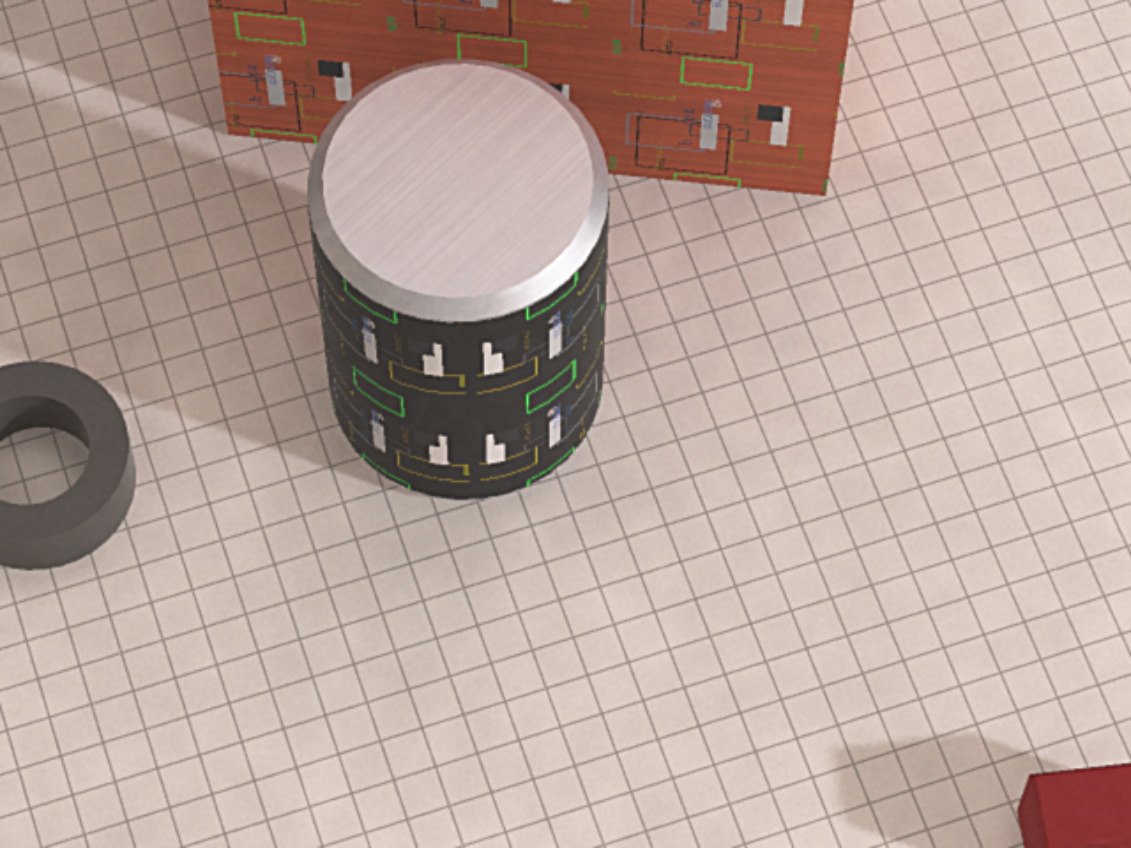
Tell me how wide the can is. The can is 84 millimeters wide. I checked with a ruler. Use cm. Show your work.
True span = 8.4 cm (your figure)
So the width is 8.4 cm.
